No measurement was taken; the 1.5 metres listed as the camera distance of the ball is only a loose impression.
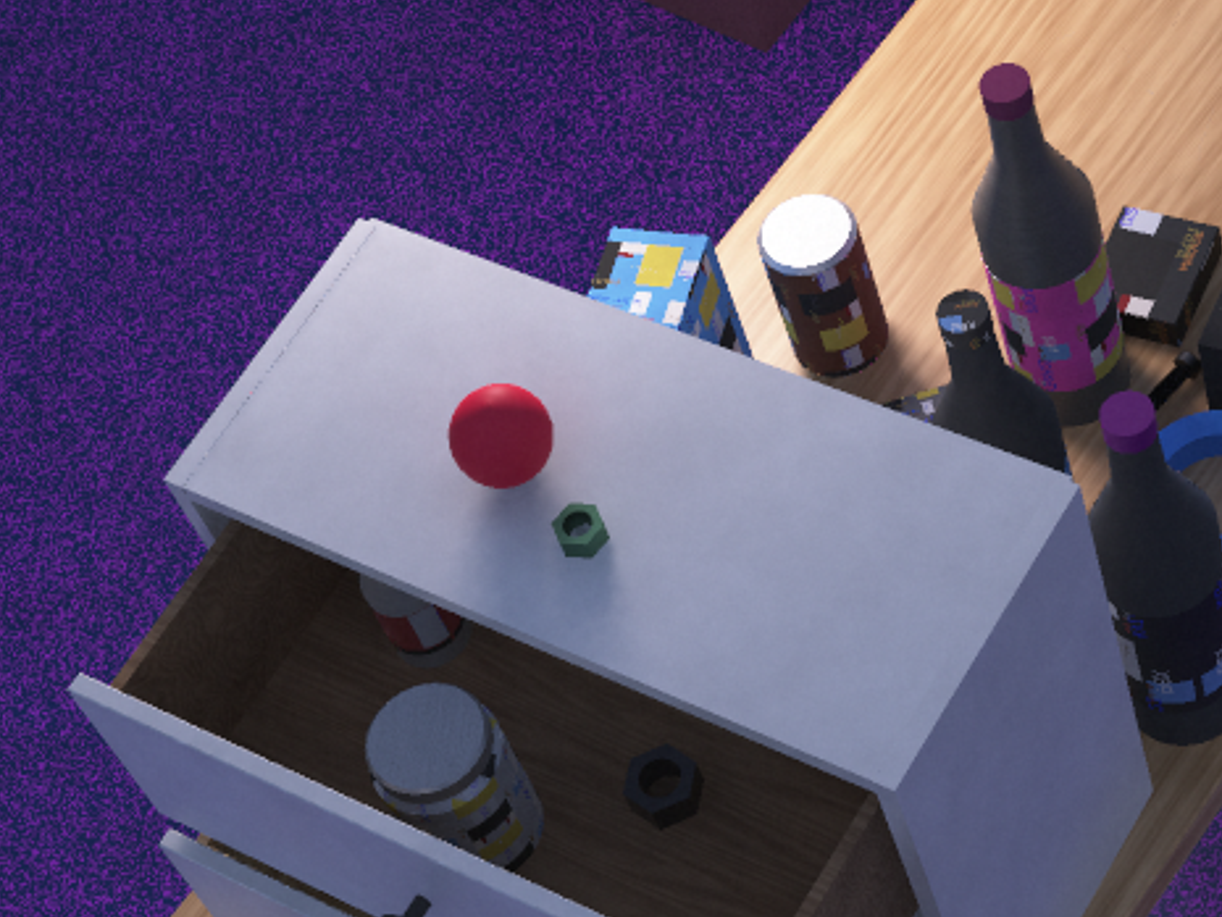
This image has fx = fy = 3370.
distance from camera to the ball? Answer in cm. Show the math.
Actual span ~ 5.5 cm
Endpoints: (450, 436), (553, 436)
Apparent span = 553 - 450 = 103 px
Depth = focal length * actual span / apparent span = 3370 * 5.5 / 103 = 180.0 cm
